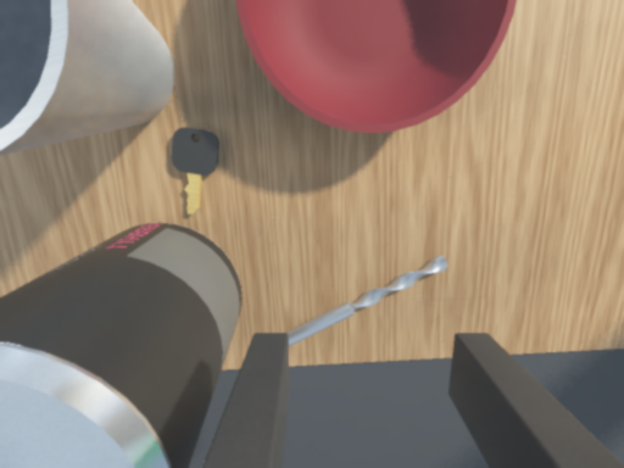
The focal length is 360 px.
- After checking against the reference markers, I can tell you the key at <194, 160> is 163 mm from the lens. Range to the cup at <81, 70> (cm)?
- approx. 7.9 centimetres
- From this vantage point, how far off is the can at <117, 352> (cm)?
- approx. 8.3 centimetres
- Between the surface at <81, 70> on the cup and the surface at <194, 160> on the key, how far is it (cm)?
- approx. 8.4 centimetres
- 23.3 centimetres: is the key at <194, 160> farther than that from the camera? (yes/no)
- no
